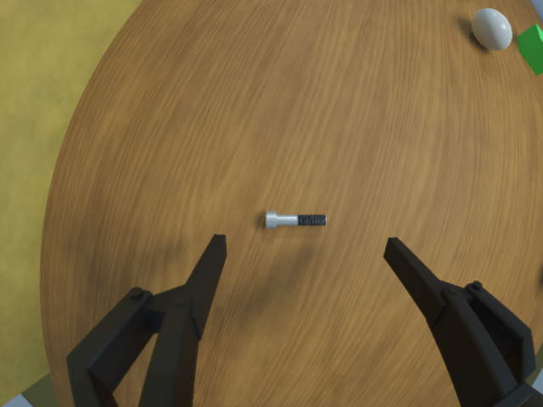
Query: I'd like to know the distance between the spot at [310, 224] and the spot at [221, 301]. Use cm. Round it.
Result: Around 8cm
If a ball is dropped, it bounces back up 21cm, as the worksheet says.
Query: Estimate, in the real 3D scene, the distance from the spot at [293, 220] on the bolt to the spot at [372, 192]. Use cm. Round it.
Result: Around 6cm
